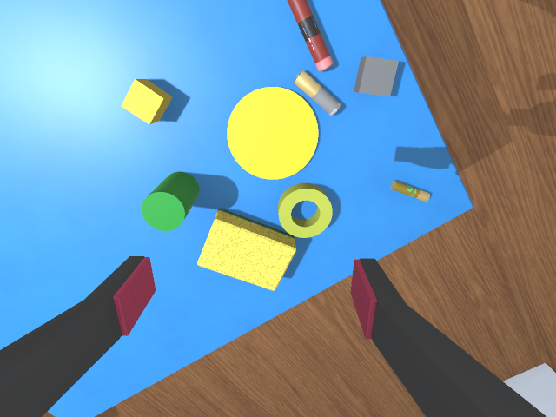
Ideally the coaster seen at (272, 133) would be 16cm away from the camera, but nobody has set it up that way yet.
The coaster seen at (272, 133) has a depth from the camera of 32cm.
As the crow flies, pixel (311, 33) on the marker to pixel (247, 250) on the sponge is 22cm.
